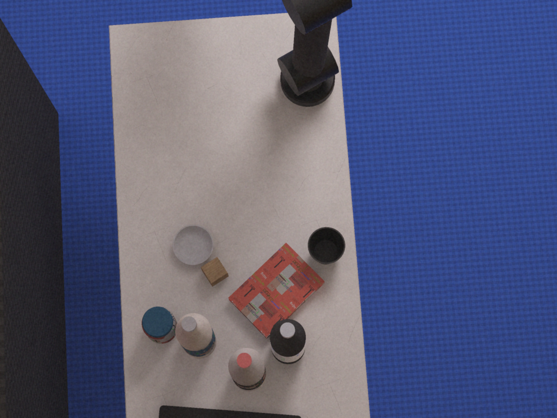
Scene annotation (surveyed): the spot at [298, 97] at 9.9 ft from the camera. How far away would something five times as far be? 49.5 ft
